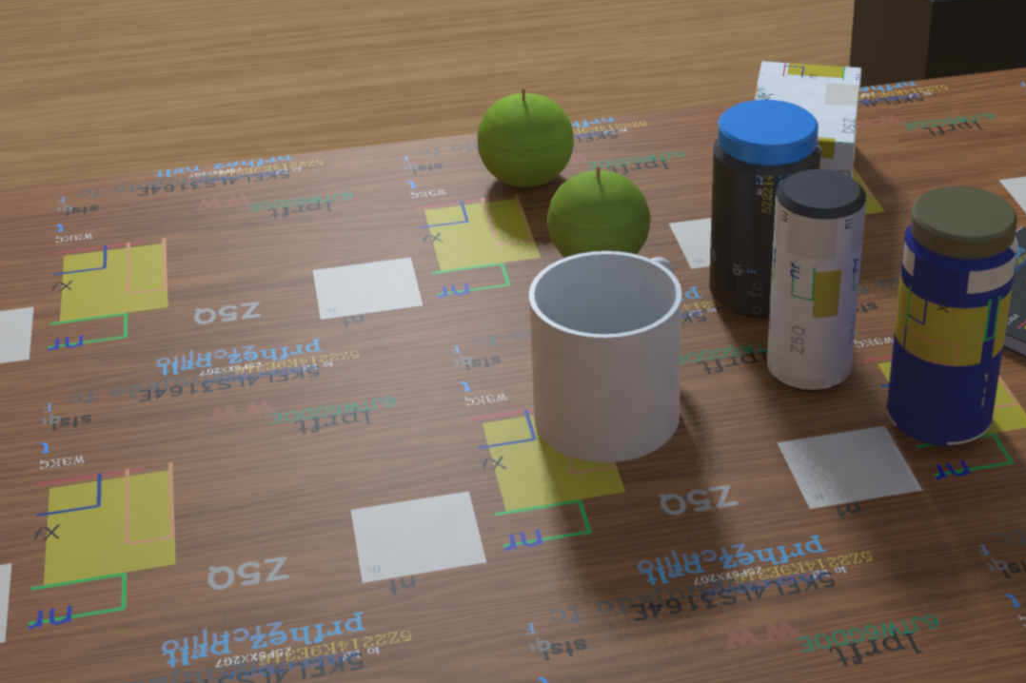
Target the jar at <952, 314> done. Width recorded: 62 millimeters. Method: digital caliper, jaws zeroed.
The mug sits 971 millimeters from the camera.
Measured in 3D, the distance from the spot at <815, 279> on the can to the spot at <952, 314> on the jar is 91 millimeters.
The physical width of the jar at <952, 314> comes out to 62 millimeters.
